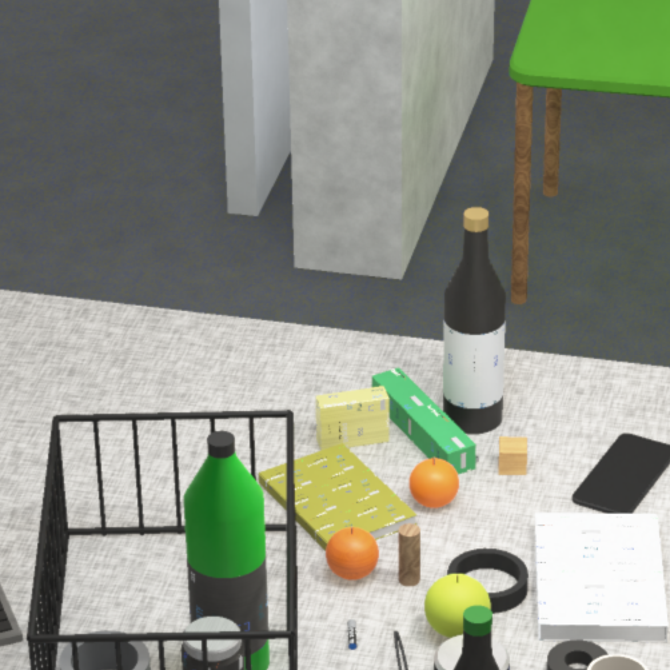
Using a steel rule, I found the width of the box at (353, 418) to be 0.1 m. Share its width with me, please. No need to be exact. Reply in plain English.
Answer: The span of the box at (353, 418) from edge to edge is 0.1 m.
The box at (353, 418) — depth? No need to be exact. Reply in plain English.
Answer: The scene depth at the box at (353, 418) is 3.8 m.
